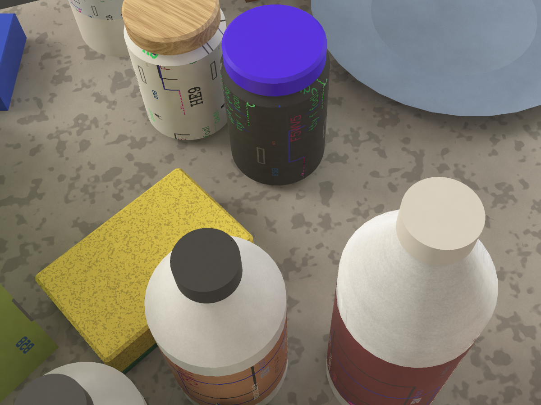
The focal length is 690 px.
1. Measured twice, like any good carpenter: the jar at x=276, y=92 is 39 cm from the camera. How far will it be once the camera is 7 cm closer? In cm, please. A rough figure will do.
32 cm
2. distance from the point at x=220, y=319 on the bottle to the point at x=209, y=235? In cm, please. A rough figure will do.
Around 4 cm
